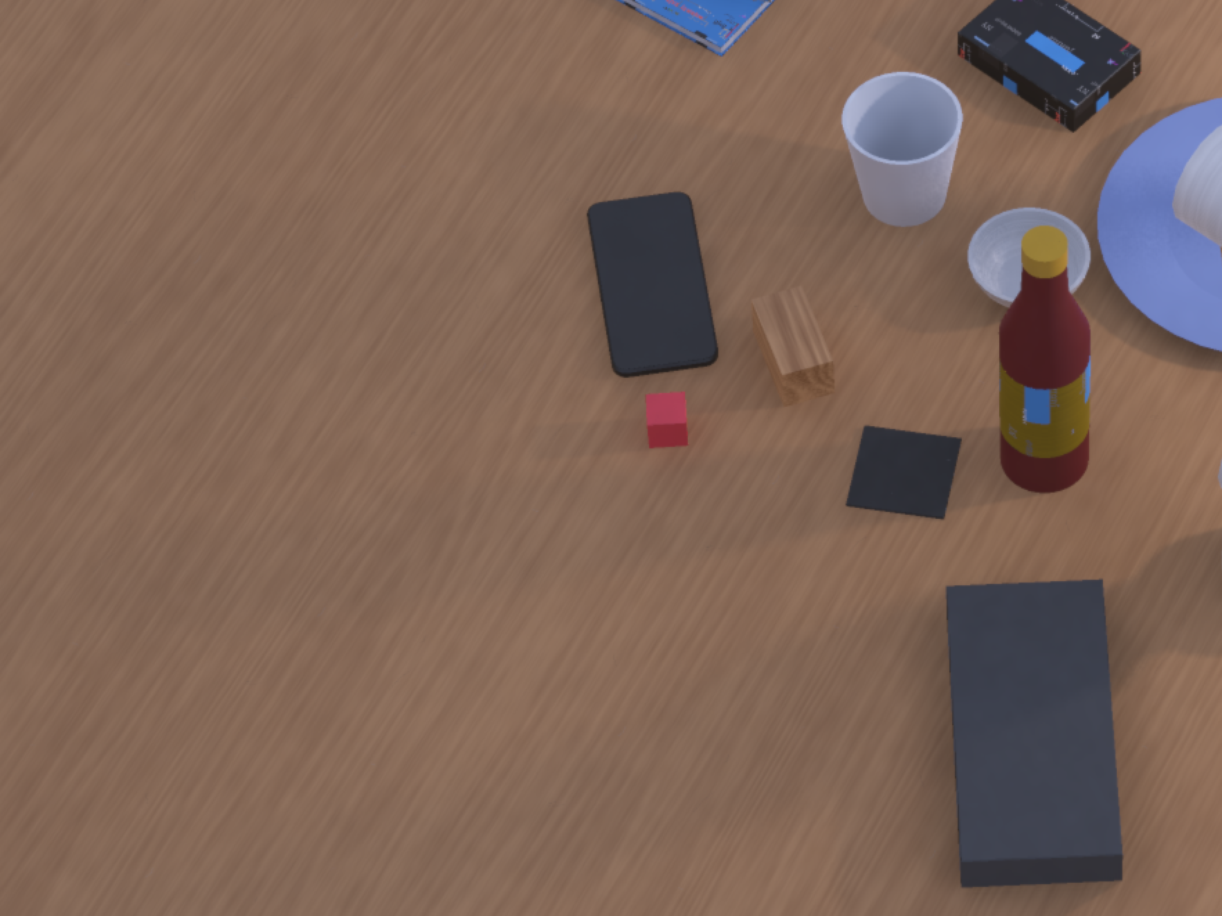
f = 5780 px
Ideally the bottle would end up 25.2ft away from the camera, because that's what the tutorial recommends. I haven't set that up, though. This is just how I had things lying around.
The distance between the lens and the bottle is 12.4ft.
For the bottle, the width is 0.2ft.
